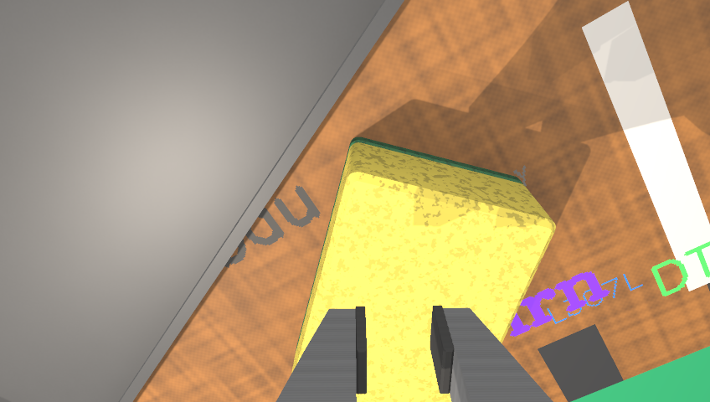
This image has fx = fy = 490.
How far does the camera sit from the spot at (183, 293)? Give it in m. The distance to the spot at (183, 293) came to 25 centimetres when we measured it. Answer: 0.25 meters
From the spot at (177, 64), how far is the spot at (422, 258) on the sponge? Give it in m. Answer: roughly 0.128 meters
